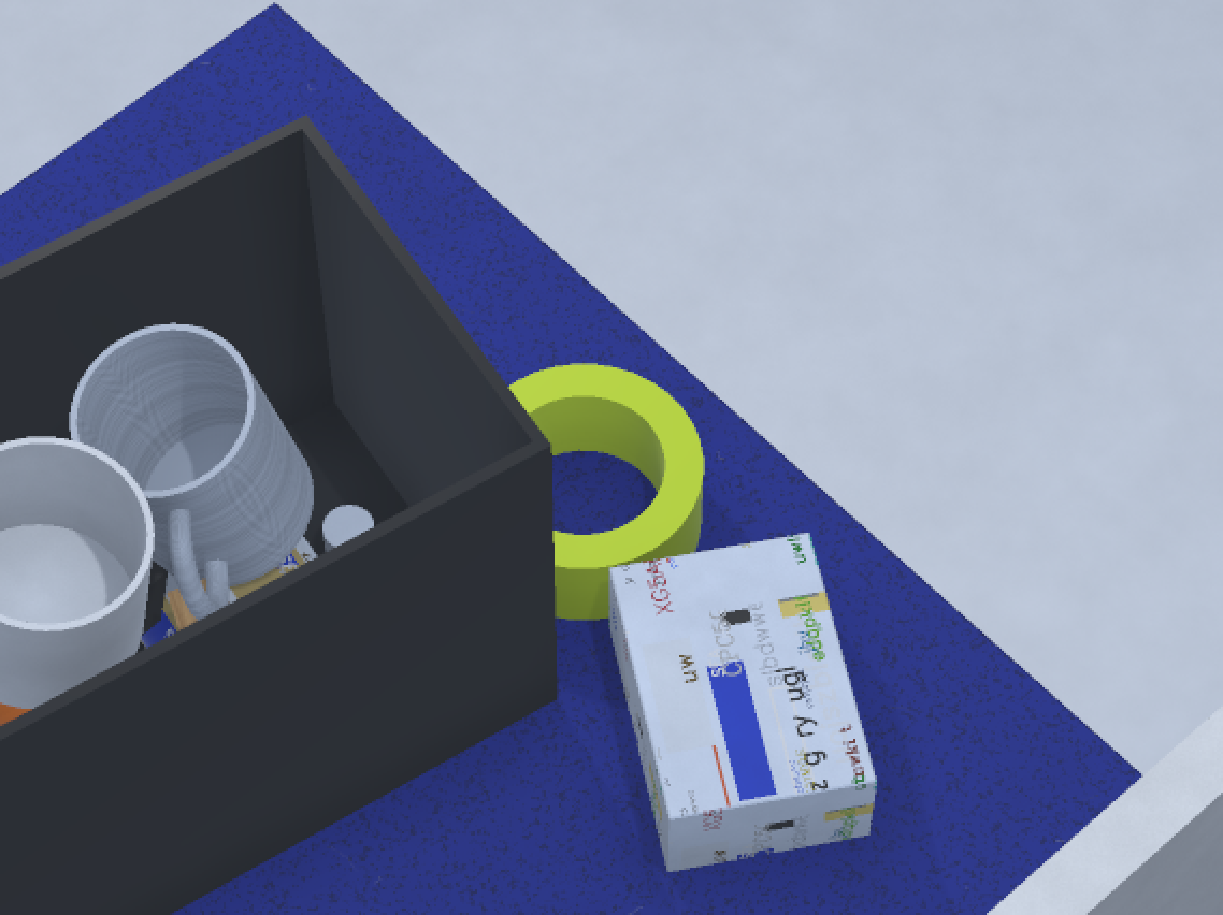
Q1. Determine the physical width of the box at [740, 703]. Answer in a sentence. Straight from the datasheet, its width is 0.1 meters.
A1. The physical width of the box at [740, 703] comes out to 0.1 meters.

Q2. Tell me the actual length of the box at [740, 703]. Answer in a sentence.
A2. The span of the box at [740, 703] along its longest direction is 0.14 meters.

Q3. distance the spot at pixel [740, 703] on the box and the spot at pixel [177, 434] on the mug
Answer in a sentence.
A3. The Euclidean distance from the spot at pixel [740, 703] on the box to the spot at pixel [177, 434] on the mug measures 0.28 meters.

